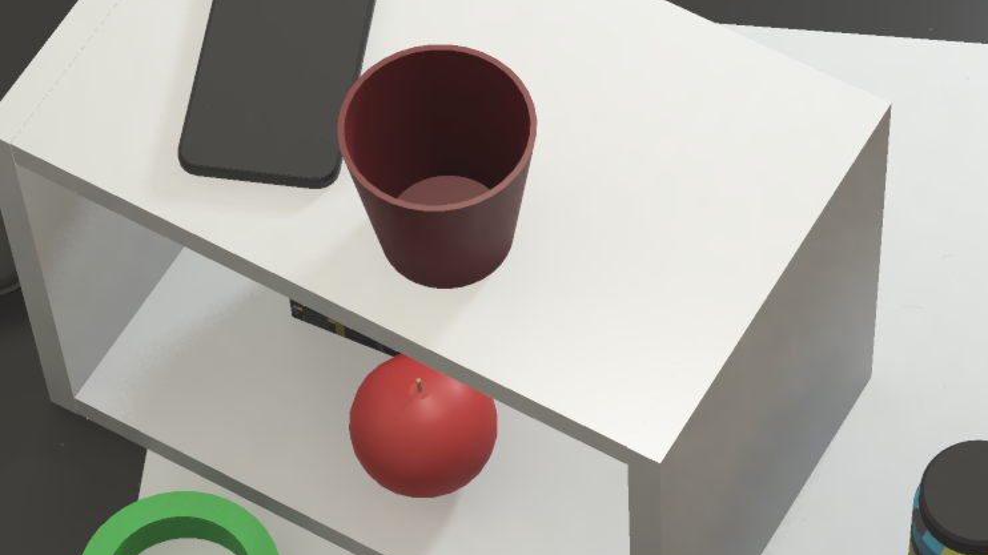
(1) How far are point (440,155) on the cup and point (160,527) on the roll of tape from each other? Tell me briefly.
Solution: approx 1 ft
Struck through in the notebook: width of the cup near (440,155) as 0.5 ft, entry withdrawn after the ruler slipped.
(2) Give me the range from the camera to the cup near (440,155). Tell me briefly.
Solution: 6.5 ft or so.
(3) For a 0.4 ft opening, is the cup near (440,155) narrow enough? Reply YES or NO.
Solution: YES.
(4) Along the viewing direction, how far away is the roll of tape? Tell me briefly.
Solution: 7.2 ft from the camera.
